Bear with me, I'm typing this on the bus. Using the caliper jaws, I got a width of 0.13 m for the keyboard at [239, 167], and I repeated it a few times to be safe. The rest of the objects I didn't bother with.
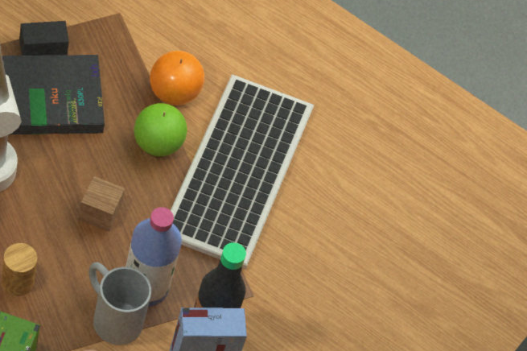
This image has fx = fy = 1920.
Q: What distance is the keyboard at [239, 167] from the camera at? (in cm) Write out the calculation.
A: Physical size = 13.0 cm, as given
Endpoints: (196, 153), (279, 188)
Size in pixels = √((279 - 196)² + (188 - 153)²) = 90 px
Depth = focal length · physical size / size in pixels = 1920 · 13.0 / 90 = 277.3 cm
